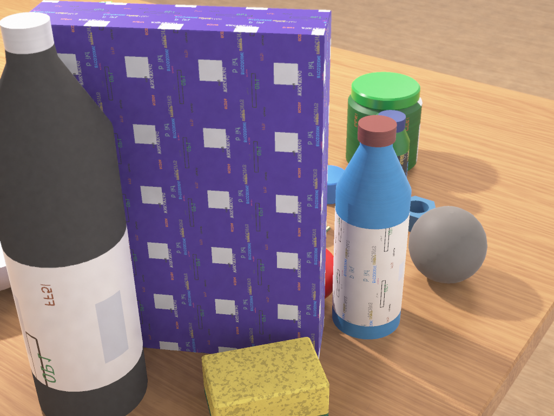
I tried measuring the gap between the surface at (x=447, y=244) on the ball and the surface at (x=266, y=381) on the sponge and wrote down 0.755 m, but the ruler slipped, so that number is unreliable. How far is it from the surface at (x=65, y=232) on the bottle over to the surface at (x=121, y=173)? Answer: 0.091 m
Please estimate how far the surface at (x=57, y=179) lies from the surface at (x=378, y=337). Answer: 0.33 m
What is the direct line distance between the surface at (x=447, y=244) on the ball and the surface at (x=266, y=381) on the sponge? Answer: 0.222 m
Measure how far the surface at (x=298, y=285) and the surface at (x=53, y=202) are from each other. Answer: 0.212 m
